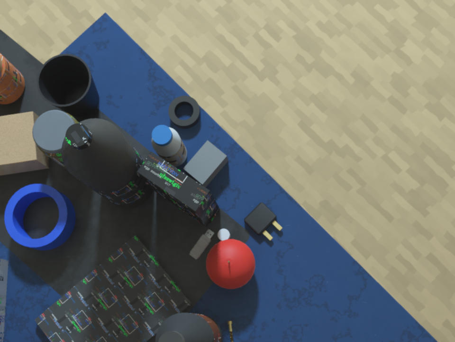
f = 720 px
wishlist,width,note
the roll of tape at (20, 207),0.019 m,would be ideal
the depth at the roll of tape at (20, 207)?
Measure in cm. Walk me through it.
Real size ~ 11.1 cm
Edges: (8, 201), (71, 233)
Apparent size = sqrt((71 - 8)**2 + (233 - 201)**2) = 71 px
Distance from the camera = focal length * real size / apparent size = 720 * 11.1 / 71 = 112.6 cm
